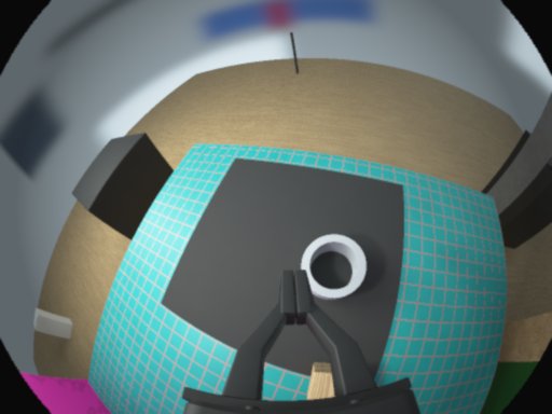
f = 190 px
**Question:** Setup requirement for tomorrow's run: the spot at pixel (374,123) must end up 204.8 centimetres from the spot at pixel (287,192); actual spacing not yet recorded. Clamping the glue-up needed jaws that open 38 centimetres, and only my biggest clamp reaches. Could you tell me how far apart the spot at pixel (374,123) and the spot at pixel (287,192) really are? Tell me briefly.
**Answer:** 188 centimetres

